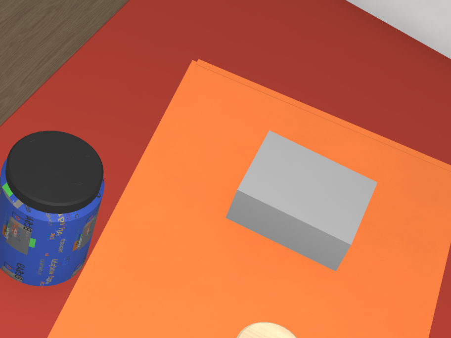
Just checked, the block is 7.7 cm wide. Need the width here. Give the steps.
True size = 7.7 cm (as stated)
Answer: 7.7 cm
